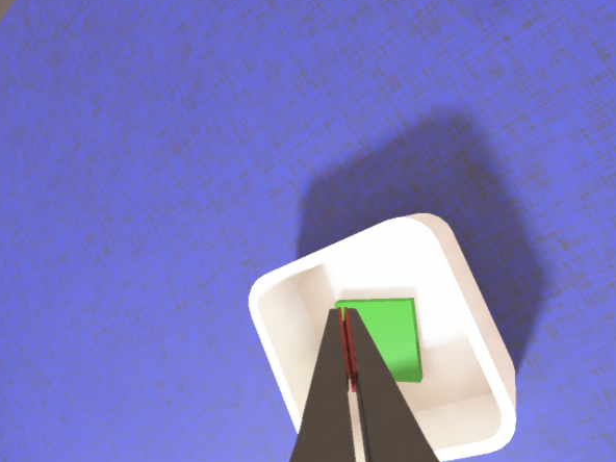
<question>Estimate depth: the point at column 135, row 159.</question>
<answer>0.332 meters</answer>
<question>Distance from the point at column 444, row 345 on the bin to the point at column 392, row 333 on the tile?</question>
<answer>0.029 meters</answer>
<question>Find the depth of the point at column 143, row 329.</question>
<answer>0.342 meters</answer>
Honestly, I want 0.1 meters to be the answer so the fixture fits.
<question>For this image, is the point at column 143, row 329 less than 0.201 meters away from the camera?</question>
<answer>no</answer>
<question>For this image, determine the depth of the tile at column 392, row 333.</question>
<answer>0.247 meters</answer>
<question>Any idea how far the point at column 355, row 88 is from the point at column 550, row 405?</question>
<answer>0.199 meters</answer>
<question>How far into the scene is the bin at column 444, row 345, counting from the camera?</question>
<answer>0.244 meters</answer>
